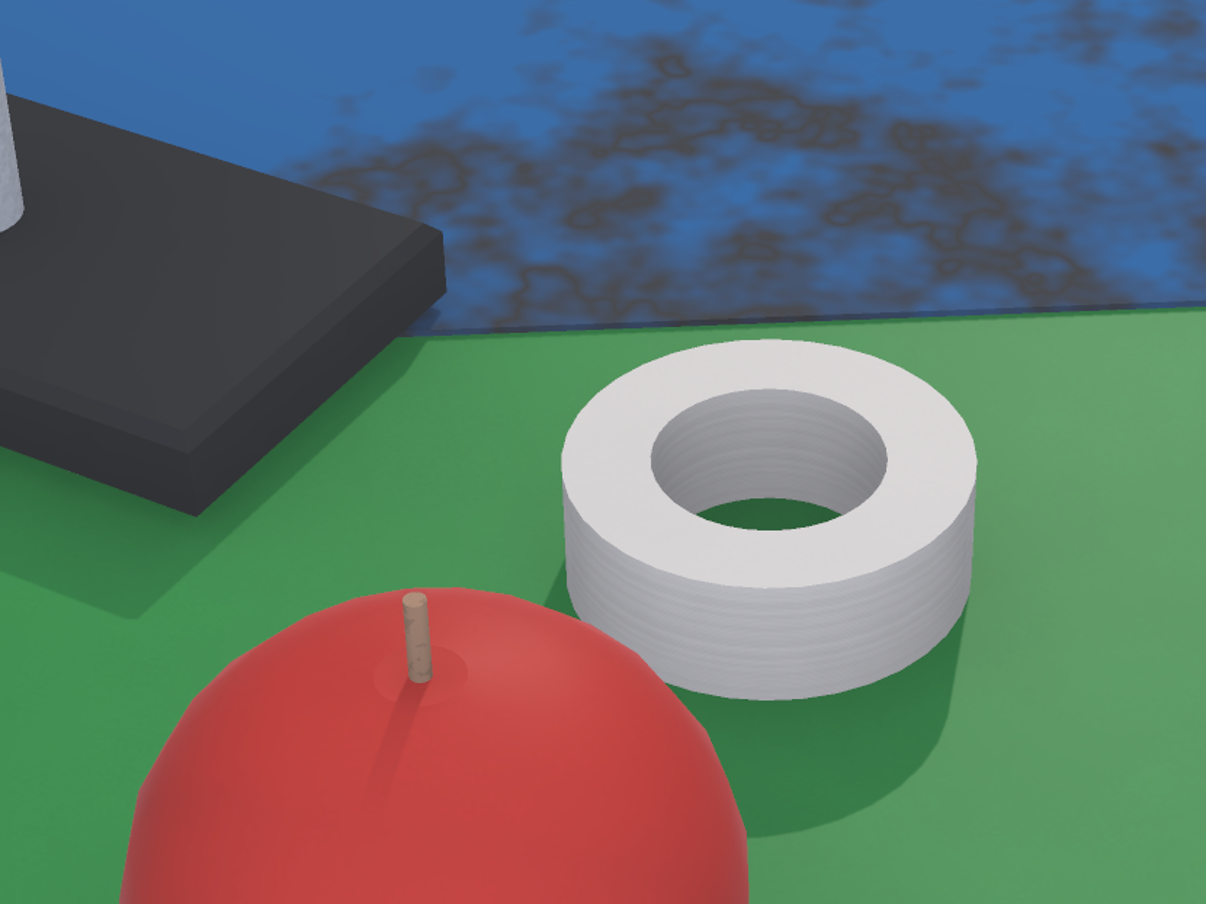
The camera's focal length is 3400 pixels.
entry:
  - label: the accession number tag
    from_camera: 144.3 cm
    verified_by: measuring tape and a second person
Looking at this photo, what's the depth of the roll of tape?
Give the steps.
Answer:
True size ≈ 5.4 cm
Edges: (564, 527), (973, 512)
Size in the image = √((973 − 564)² + (527 − 512)²) = 409 px
Depth = focal length × true size ÷ size in the image = 3400 × 5.4 ÷ 409 = 44.9 cm
